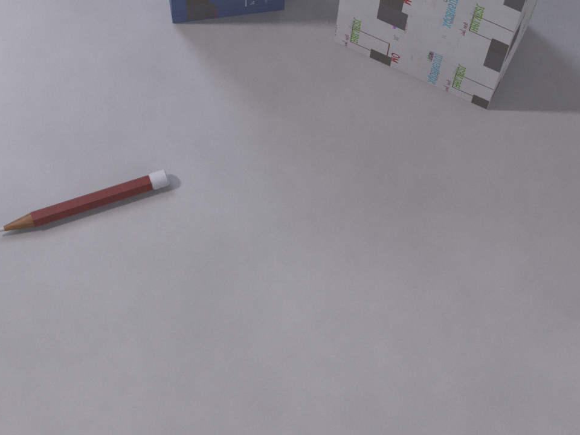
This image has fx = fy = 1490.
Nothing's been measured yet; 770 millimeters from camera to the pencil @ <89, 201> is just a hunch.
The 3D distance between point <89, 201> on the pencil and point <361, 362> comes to 174 millimeters.
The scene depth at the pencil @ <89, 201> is 824 millimeters.
